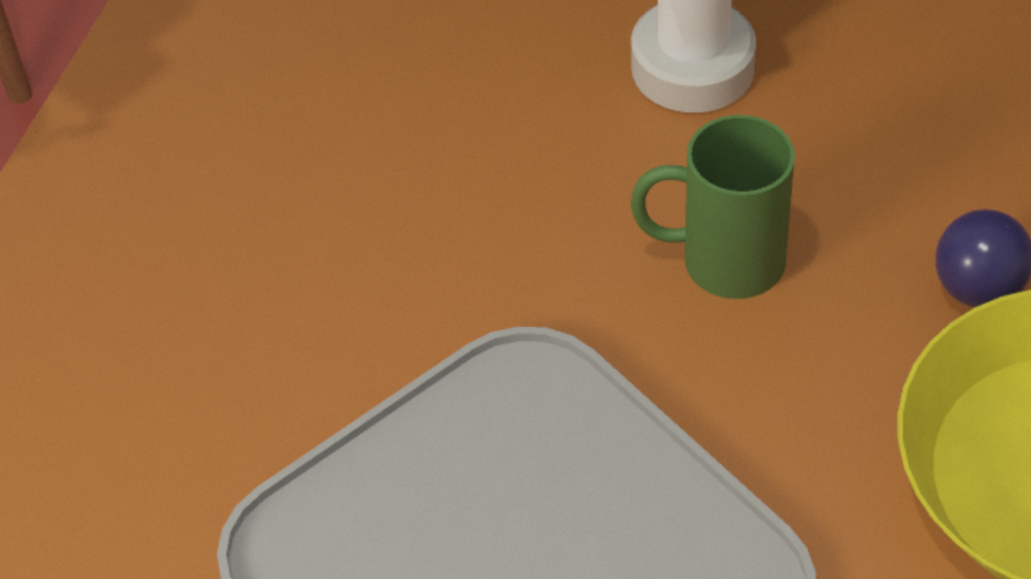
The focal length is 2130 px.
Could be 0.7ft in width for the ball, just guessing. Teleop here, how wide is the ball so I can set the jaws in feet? About 0.2ft.
